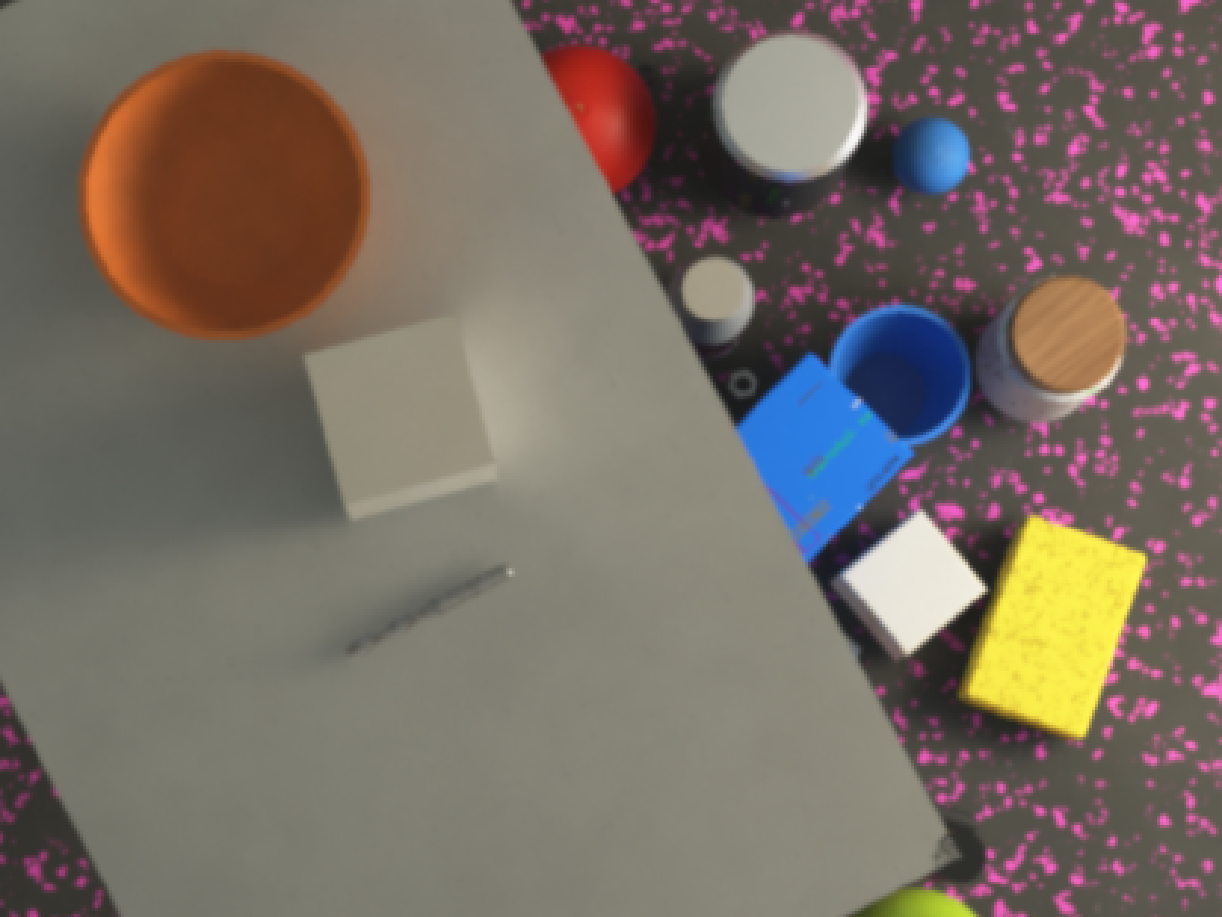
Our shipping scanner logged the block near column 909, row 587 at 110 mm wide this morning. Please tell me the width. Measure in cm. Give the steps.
Physical size ≈ 11.0 cm (from the question)
No estimate is needed, so the answer is 11.0 cm.
